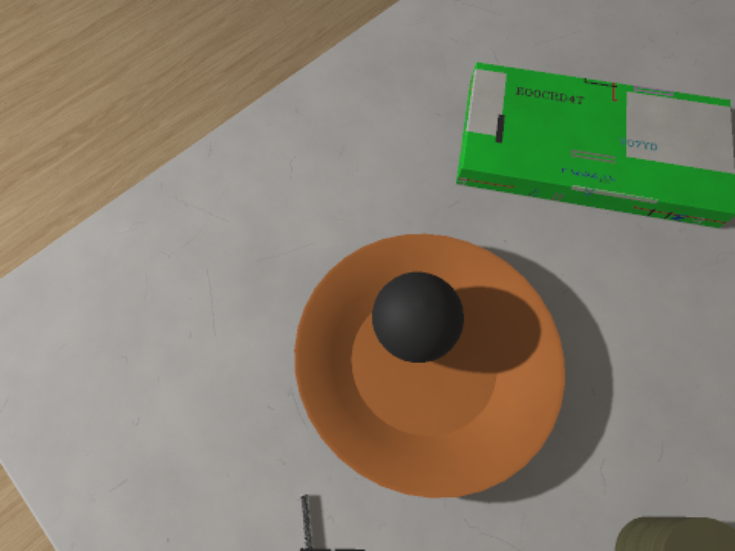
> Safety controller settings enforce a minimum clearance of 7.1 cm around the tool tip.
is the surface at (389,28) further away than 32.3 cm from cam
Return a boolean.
true
